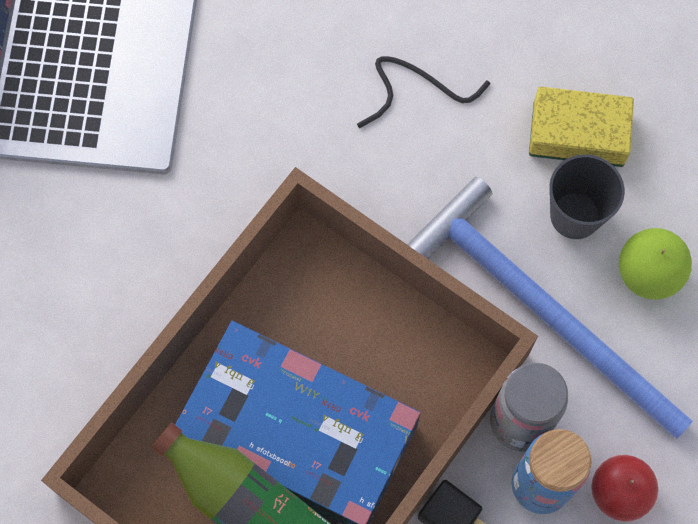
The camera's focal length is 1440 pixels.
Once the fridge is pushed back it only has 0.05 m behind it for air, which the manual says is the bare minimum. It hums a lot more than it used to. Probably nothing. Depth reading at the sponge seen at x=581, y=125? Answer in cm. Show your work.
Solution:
Physical span ≈ 7.1 cm
Opposite edges: (578, 154), (586, 91)
Apparent span = √((586 - 578)² + (154 - 91)²) = 64 px
Depth = focal length · physical span / apparent span = 1440 · 7.1 / 64 = 159.8 cm
